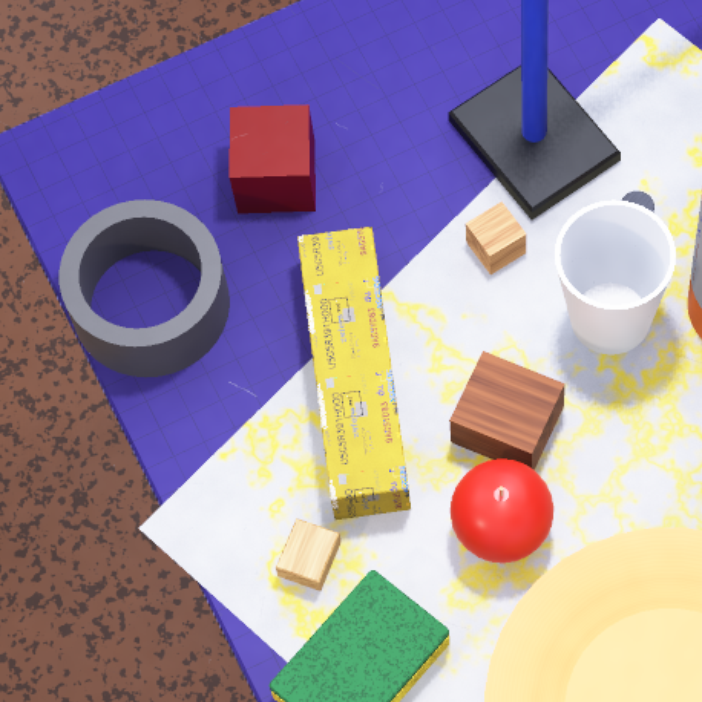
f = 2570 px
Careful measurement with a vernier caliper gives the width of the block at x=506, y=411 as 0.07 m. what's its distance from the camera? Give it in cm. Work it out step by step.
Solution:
Actual span = 7.0 cm (as stated)
Endpoints: (461, 394), (551, 430)
Apparent span = √((551 - 461)² + (430 - 394)²) = 97 px
Distance from the camera = focal length × actual span / apparent span = 2570 × 7.0 / 97 = 185.5 cm
